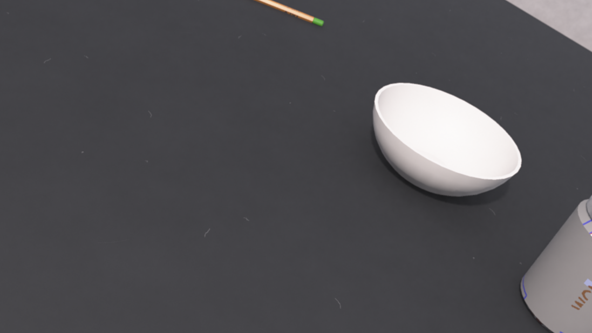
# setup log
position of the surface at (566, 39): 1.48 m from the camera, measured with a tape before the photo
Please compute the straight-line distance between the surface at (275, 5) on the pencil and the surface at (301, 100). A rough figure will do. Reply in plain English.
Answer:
Straight-line distance, the surface at (275, 5) on the pencil to the surface at (301, 100): 0.27 m.
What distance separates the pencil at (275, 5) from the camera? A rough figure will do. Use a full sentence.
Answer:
Measured from the camera, the pencil at (275, 5) is 1.06 m away.
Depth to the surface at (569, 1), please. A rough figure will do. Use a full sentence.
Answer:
The z-distance from the camera to the surface at (569, 1) is 3.63 m.
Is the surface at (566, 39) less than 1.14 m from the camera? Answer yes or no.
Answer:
No
